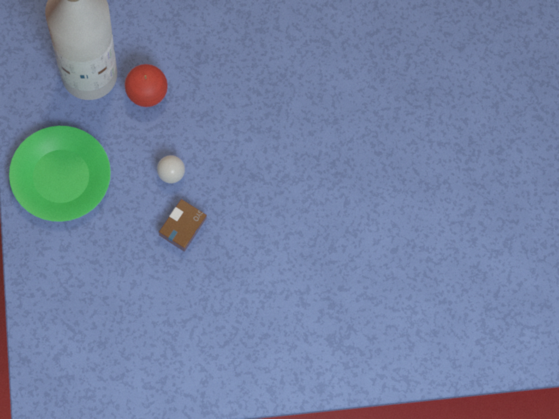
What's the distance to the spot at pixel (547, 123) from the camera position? 1.92 metres
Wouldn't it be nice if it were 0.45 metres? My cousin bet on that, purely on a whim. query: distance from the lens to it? 1.92 metres
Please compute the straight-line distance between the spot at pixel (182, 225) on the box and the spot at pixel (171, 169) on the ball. 0.09 metres
